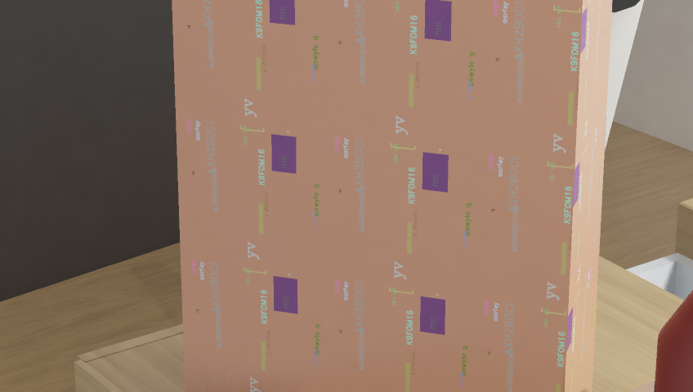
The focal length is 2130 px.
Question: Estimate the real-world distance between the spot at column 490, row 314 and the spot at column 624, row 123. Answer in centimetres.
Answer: Approx. 425.9 cm.

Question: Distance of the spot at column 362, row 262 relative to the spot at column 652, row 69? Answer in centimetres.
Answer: Approx. 415.7 cm.

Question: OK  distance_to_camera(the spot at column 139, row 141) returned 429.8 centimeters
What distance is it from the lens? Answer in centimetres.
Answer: 429.8 cm.

